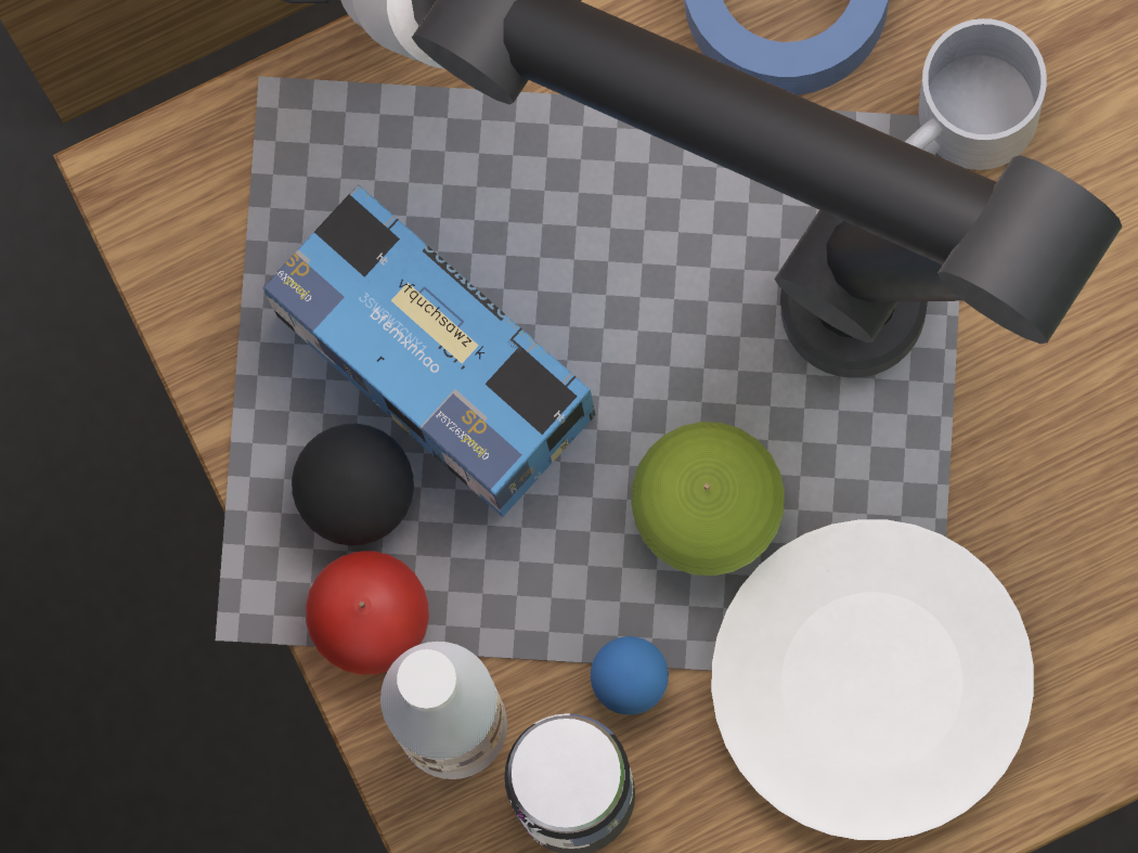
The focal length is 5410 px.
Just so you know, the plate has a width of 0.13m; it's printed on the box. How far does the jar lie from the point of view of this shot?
approximately 2.11m
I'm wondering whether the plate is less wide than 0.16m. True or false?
true
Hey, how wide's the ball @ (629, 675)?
approximately 0.03m
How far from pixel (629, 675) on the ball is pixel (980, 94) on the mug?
approximately 0.29m
